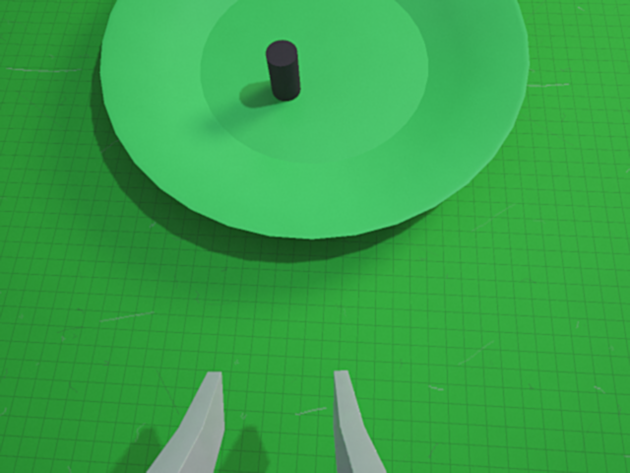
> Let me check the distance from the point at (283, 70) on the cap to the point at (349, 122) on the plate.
Approx. 0.05 metres.
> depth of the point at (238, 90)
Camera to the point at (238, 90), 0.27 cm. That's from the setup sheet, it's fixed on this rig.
I think there's been a mix-up: it looks like 0.27 metres, not 0.27 cm.
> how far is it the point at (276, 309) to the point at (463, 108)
Approx. 0.14 metres.
